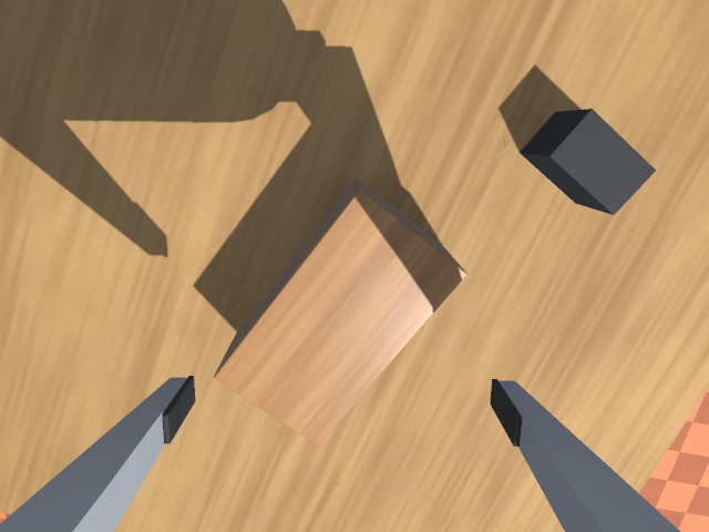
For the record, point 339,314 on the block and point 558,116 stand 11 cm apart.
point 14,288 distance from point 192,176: 9 cm.
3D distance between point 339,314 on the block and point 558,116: 11 cm.
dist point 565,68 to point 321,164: 10 cm.
